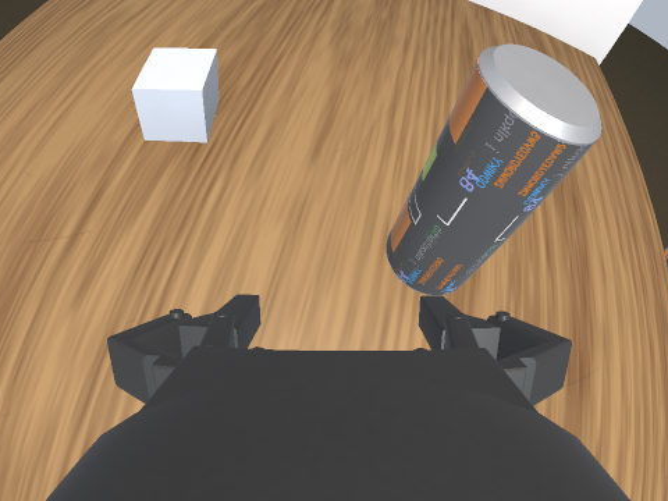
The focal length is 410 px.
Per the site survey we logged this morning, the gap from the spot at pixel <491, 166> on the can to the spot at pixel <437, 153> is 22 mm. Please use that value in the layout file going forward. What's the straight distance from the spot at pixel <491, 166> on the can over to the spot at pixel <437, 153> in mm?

22

